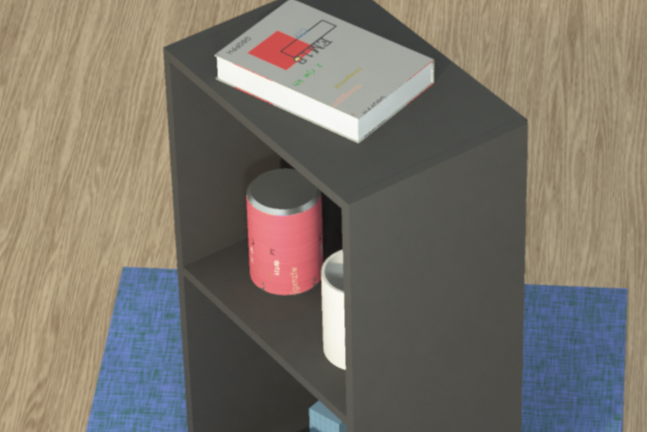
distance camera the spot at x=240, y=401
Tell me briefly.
Estimated at 3.45 meters.

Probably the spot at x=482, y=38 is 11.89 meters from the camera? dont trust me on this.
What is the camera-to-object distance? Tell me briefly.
Around 5.41 meters.

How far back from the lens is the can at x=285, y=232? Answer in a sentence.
The camera is 3.2 meters from the can at x=285, y=232.

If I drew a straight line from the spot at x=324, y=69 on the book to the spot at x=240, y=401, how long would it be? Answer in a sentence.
It's about 0.53 meters.

